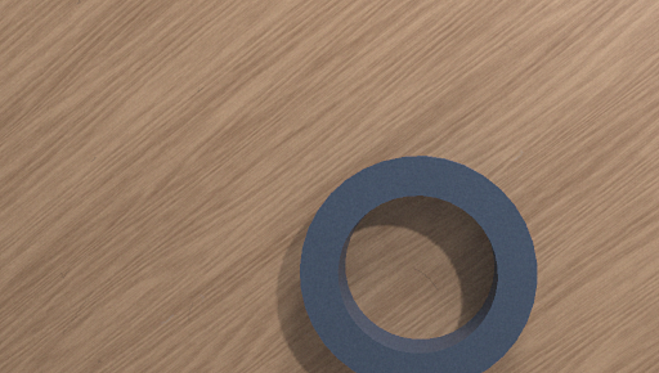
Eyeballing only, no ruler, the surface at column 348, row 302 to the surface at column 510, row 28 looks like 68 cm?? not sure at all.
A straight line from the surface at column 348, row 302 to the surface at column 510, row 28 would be 15.6 cm long.
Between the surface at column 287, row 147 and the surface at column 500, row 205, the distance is 11.1 cm.
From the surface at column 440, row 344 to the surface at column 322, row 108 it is 13.1 cm.
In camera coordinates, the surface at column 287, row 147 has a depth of 34.4 cm.
